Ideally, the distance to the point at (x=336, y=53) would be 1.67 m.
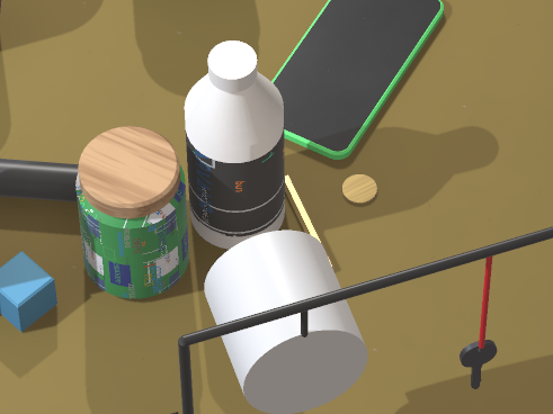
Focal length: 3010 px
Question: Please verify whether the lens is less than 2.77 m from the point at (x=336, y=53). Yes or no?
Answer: Yes.

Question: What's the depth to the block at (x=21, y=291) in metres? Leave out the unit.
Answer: 1.89

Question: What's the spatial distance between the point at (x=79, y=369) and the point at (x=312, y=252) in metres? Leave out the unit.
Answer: 0.23

